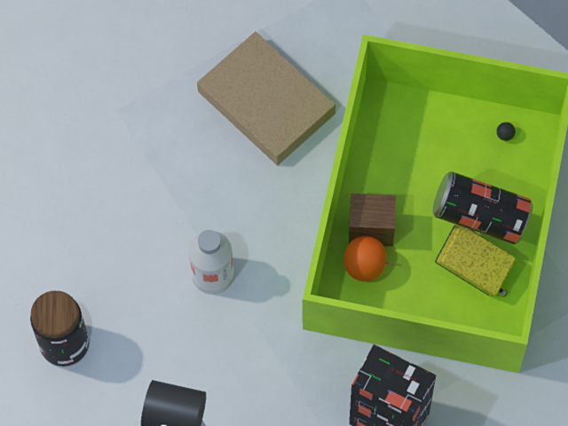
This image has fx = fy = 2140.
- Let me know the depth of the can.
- ~2.86 m
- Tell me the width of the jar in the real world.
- ~0.07 m
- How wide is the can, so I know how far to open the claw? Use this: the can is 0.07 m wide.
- 0.07 m
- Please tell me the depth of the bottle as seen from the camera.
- ~3.06 m
